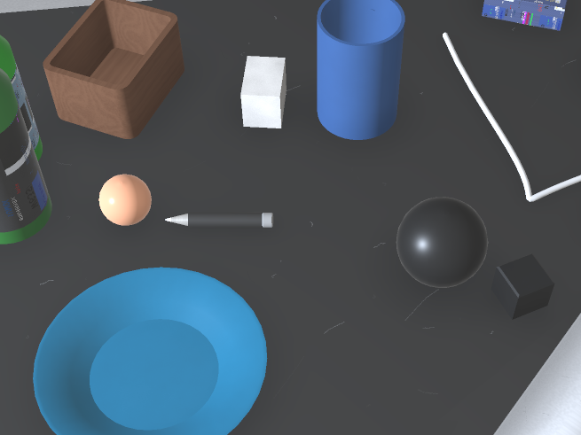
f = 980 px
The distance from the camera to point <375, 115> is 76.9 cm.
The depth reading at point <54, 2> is 190.4 cm.
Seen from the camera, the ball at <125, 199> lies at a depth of 70.7 cm.
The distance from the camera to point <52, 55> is 77.7 cm.
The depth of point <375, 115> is 76.9 cm.
